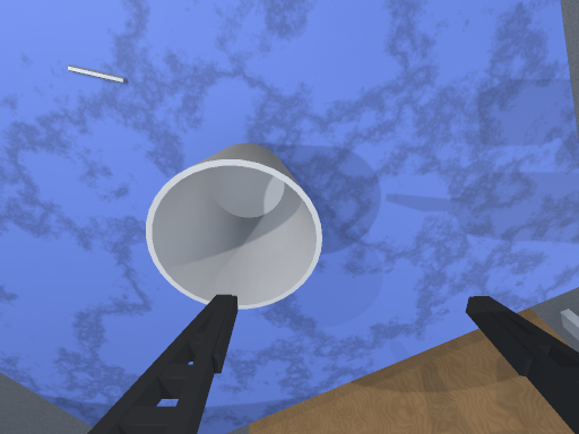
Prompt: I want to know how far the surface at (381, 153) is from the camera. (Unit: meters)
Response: 0.235 m

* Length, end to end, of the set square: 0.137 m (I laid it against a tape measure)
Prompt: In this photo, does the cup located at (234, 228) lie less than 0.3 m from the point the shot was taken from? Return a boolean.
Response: true

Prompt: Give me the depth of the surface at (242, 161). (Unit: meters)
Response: 0.139 m

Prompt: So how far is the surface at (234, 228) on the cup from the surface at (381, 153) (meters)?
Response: 0.129 m

